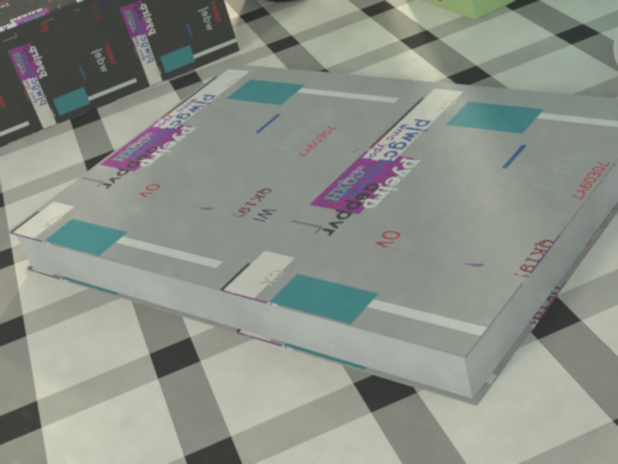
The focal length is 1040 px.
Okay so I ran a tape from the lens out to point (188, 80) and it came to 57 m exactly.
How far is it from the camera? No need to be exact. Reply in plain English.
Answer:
That 57 m doesn't fit this picture. I'd estimate 57 centimetres.
